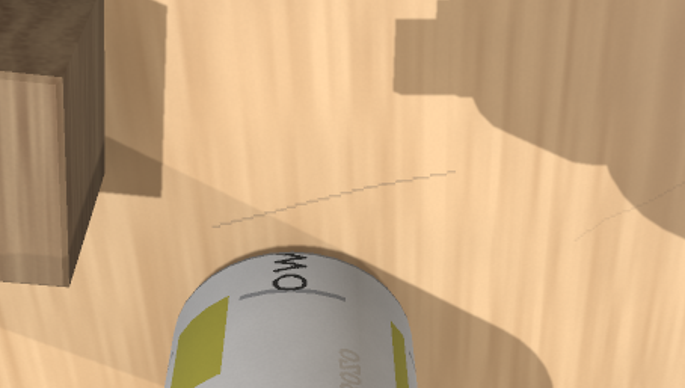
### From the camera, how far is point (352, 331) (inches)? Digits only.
10.1

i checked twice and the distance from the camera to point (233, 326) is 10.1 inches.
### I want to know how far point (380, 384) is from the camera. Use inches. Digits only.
9.7

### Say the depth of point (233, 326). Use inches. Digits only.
10.1

